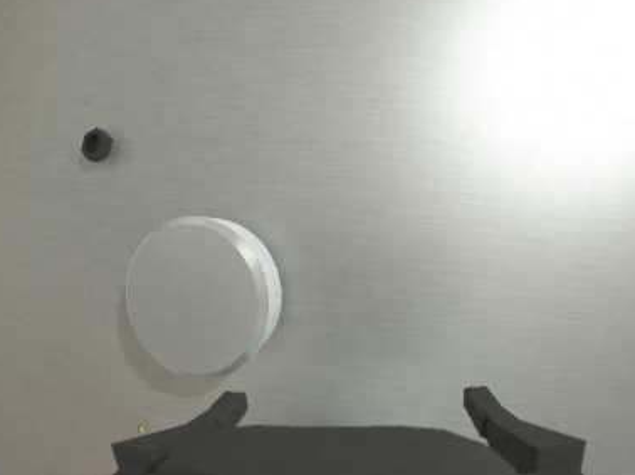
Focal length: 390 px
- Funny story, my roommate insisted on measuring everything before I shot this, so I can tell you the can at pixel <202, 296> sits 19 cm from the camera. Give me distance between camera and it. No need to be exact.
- 19 cm
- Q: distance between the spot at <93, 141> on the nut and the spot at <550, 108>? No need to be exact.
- 30 cm
